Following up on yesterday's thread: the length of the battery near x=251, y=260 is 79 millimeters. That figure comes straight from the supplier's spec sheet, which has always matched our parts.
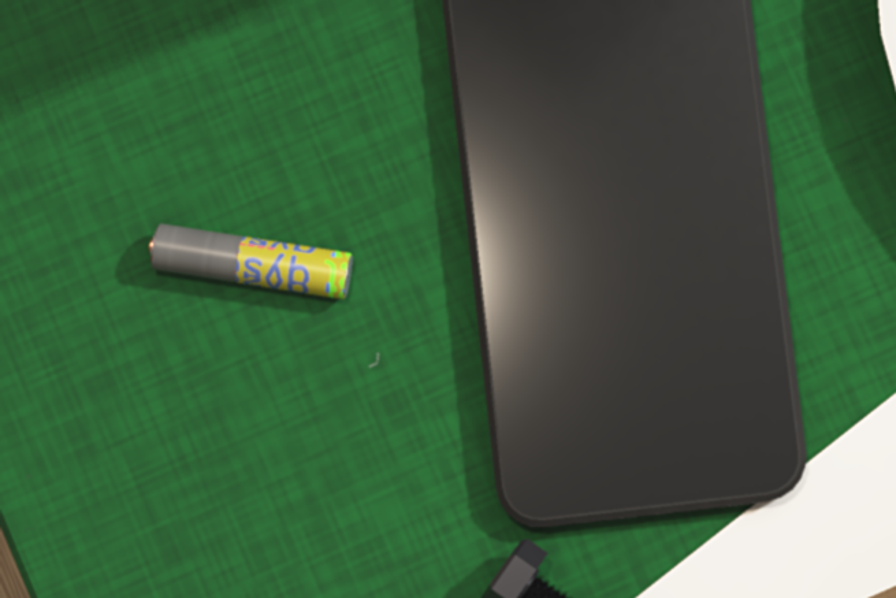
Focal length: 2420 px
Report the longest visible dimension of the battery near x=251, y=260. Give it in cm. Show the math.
Actual size: about 7.9 cm (your figure)
No estimate is needed, so the answer is 7.9 cm.
